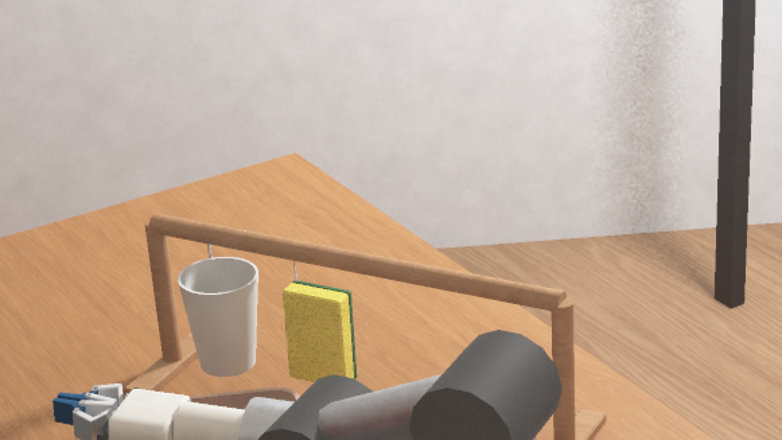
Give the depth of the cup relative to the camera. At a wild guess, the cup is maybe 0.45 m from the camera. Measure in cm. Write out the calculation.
True size ≈ 7.5 cm
Edges: (187, 316), (256, 316)
Size in pixels = 256 - 187 = 69 px
Focal length ≈ 1920 px
Distance = focal length * true size / size in pixels = 1920 * 7.5 / 69 = 208.7 cm
